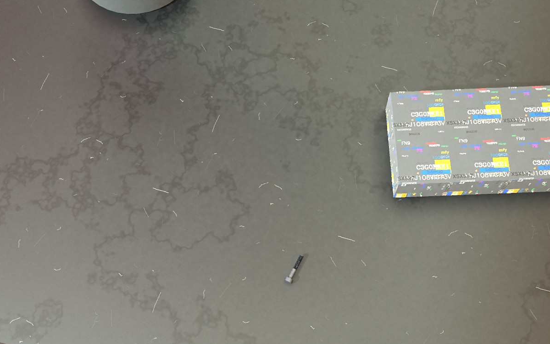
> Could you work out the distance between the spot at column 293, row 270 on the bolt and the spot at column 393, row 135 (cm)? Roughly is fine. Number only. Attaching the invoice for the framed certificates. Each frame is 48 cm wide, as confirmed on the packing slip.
15
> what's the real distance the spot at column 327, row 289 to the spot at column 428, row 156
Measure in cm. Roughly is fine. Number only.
15
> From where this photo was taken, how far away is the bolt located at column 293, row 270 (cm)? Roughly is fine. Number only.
65
